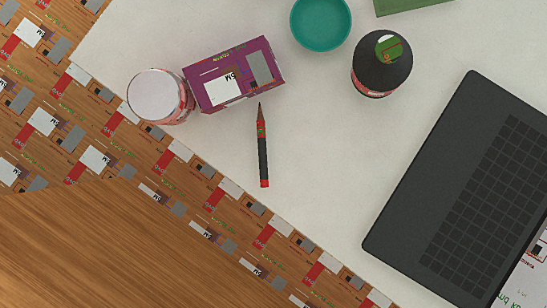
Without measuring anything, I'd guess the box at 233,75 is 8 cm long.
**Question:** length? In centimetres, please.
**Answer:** 12 cm

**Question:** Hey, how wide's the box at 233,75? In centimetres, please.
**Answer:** 7 cm

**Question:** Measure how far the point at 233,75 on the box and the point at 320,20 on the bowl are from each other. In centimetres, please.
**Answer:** 17 cm

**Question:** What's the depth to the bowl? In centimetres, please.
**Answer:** 109 cm

